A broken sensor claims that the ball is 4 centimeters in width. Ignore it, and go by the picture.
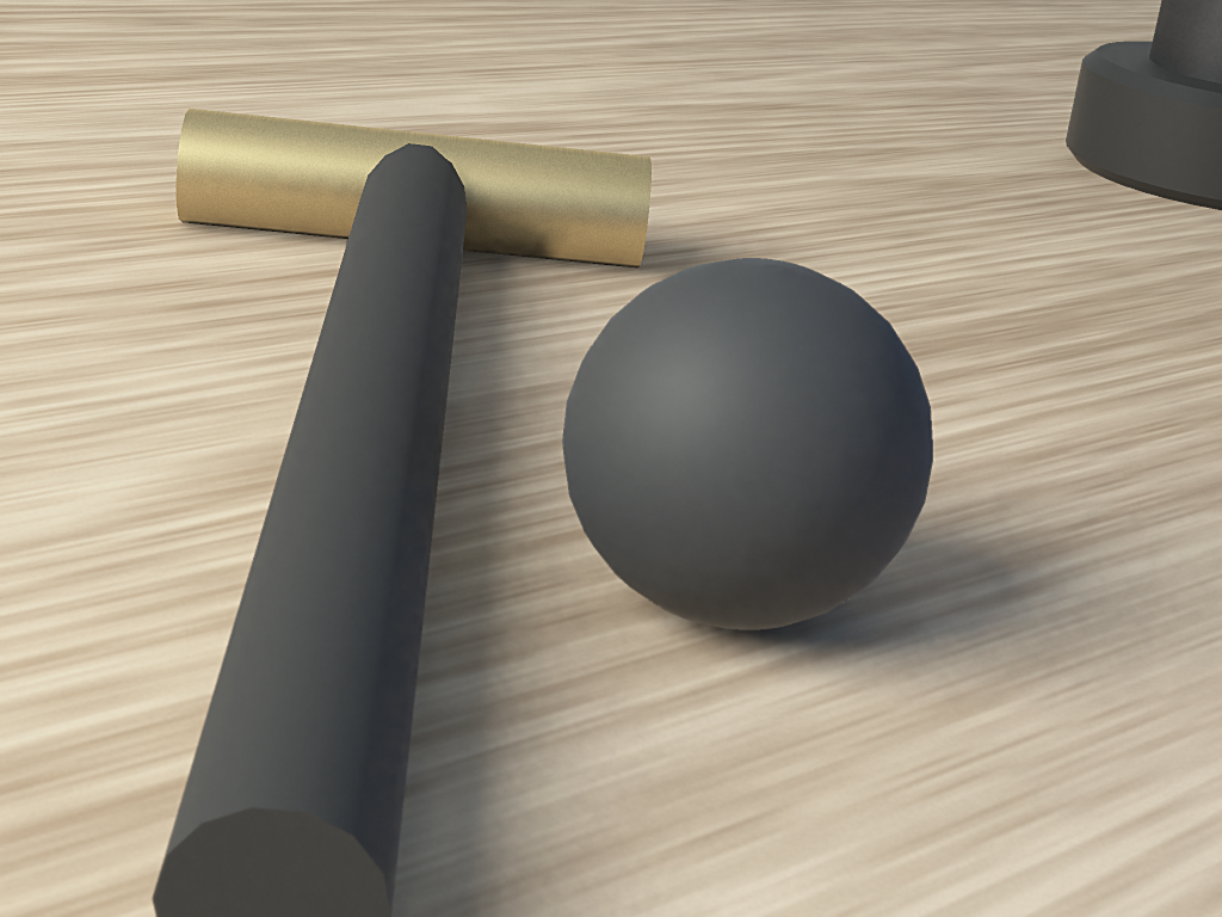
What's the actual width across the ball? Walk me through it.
Depth: about 29.3 cm
Edge pixels: (593, 546), (900, 341)
Size in the image = sqrt((900 - 593)^2 + (546 - 341)^2) = 369 px
Focal length: about 1970 px
Actual size = depth * size in the image / focal length = 29.3 * 369 / 1970 = 5.5 cm
